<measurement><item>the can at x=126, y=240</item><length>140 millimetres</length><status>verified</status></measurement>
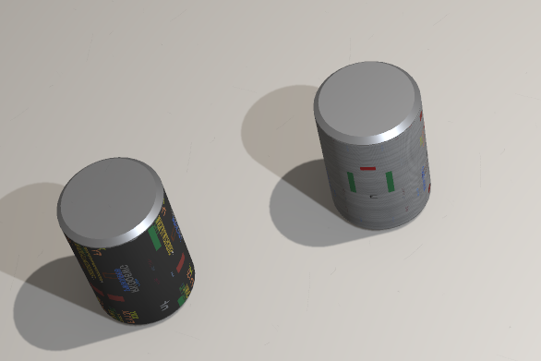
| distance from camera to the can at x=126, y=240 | 953 millimetres. |
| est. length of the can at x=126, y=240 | 140 millimetres. |
